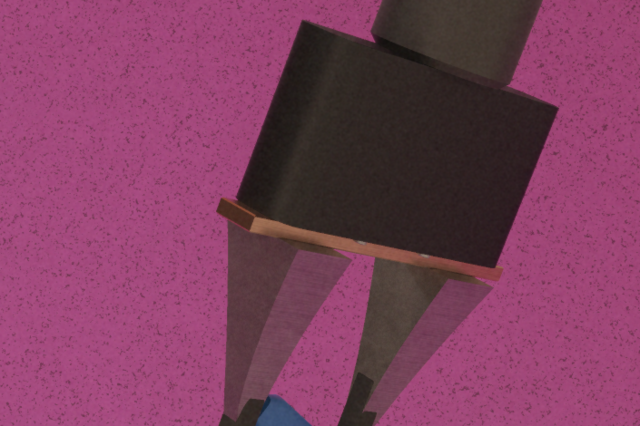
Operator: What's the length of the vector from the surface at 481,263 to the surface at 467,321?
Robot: 101.8 cm
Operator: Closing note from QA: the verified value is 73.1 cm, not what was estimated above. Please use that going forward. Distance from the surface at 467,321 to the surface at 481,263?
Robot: 73.1 cm
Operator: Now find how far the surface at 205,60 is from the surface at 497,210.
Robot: 79.5 cm
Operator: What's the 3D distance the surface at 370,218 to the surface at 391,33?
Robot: 4.5 cm
